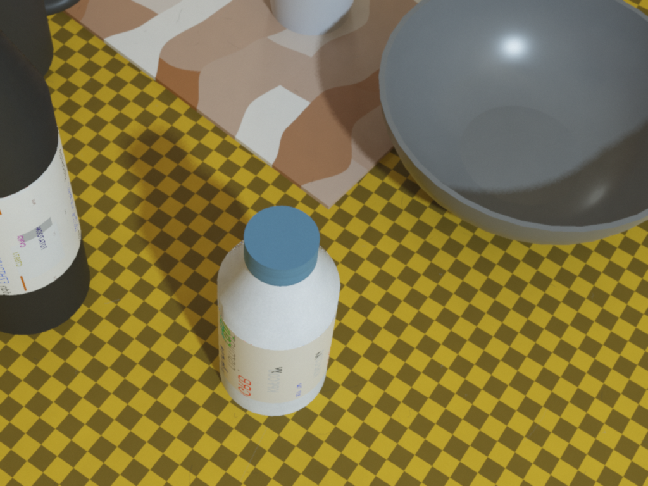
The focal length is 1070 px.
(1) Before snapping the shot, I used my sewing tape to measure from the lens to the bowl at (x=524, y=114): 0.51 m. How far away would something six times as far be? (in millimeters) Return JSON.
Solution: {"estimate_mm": 3060}
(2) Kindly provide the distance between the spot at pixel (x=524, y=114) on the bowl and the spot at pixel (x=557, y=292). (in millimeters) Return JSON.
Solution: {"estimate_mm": 94}
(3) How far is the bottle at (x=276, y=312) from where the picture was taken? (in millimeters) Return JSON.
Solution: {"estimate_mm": 364}
